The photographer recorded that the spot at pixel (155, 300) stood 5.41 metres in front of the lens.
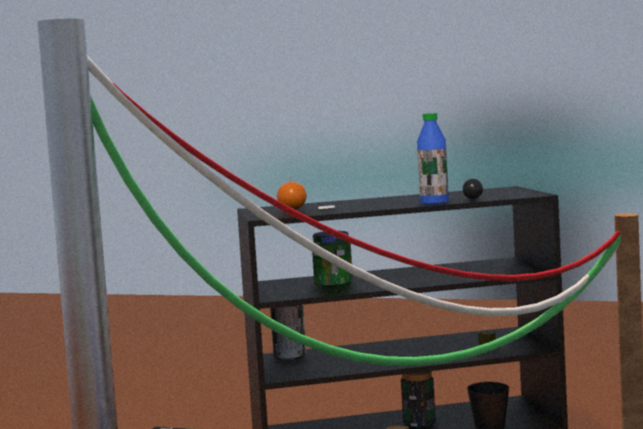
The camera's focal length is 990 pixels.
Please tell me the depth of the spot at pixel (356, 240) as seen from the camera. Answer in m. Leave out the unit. 0.475
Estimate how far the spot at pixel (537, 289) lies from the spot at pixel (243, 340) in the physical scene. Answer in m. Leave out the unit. 2.404
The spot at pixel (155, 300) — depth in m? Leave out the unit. 5.41
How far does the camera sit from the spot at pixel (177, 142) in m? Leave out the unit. 0.438
